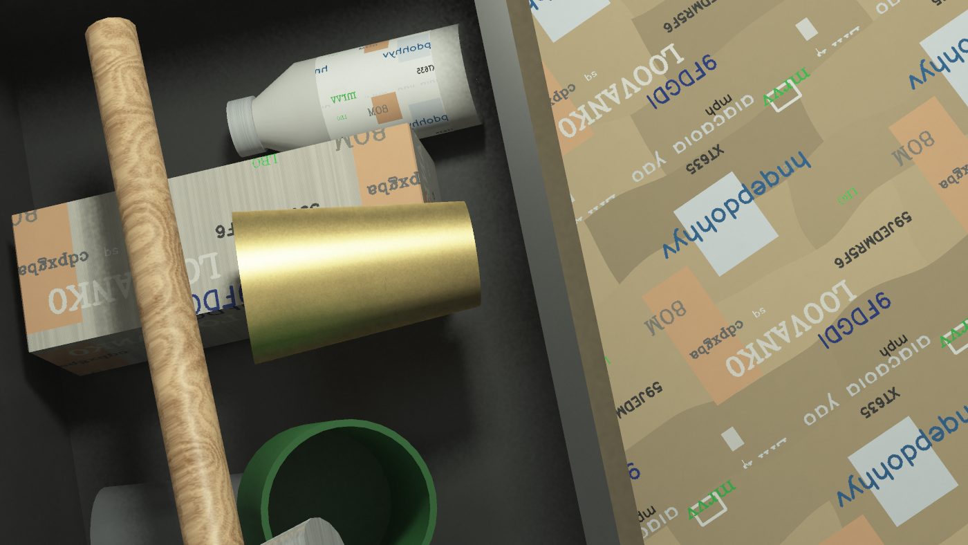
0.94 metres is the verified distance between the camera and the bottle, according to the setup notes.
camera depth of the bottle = 0.94 metres.
